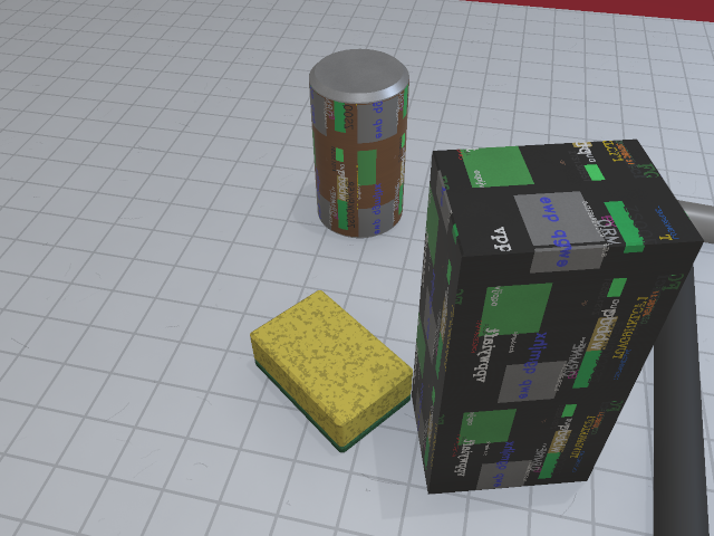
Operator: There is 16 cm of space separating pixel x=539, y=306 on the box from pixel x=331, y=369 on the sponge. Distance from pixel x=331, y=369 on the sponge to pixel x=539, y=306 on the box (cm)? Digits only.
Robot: 16
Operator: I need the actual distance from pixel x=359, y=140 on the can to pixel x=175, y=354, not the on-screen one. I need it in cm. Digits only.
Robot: 19
